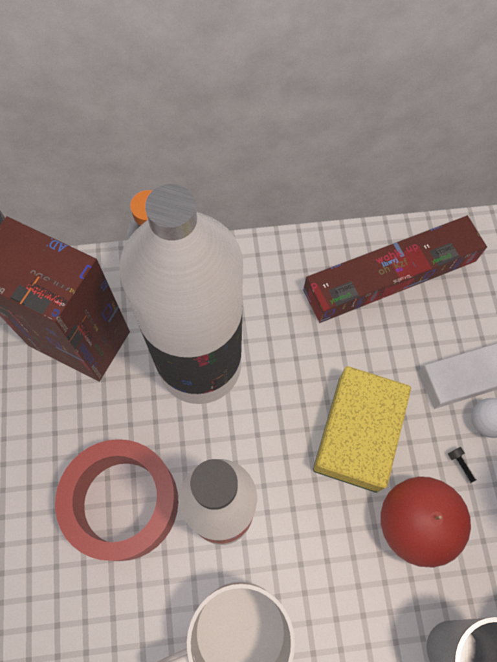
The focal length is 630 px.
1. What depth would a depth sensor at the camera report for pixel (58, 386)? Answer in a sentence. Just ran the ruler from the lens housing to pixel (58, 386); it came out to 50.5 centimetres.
It's 50.5 centimetres.
